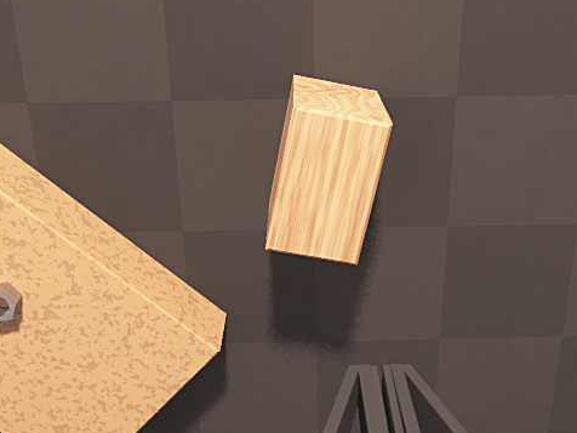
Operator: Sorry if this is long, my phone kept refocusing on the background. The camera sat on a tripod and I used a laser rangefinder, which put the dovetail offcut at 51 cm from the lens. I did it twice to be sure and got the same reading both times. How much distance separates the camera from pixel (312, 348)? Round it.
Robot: Roughly 32 cm.
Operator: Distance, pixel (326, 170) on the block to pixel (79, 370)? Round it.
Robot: Around 14 cm.
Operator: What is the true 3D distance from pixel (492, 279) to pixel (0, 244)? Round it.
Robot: Just about 20 cm.
